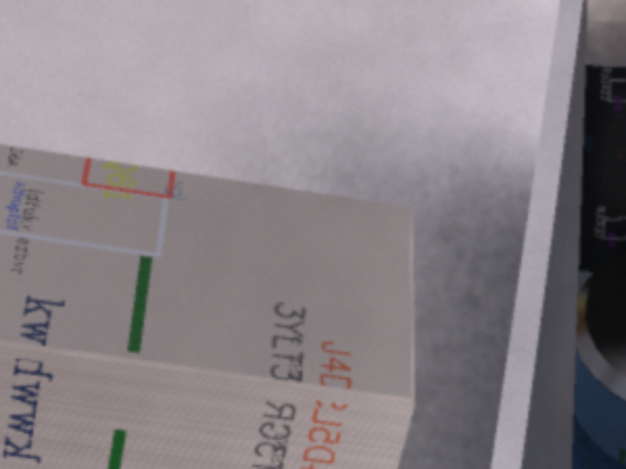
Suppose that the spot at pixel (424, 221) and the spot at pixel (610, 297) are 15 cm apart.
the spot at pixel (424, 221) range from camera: 54.9 cm
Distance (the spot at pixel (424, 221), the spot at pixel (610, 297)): 15 cm
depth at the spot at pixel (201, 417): 41.4 cm
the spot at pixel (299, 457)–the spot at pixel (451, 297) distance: 15 cm
